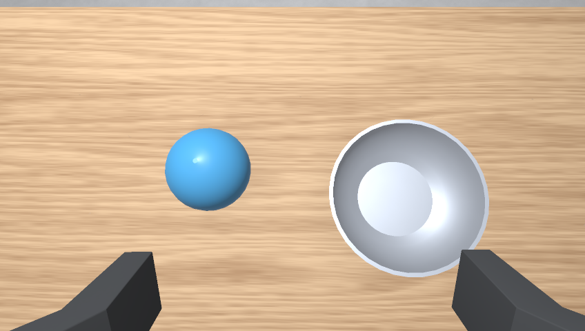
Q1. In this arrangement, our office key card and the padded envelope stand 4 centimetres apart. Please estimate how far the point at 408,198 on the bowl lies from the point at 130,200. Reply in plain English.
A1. Straight-line distance, the point at 408,198 on the bowl to the point at 130,200: 25.1 centimetres.

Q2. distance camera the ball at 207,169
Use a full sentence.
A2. The camera sees the ball at 207,169 at a depth of 21 centimetres.

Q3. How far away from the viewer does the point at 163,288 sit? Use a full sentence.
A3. The camera depth at the point at 163,288 is 25.7 centimetres.

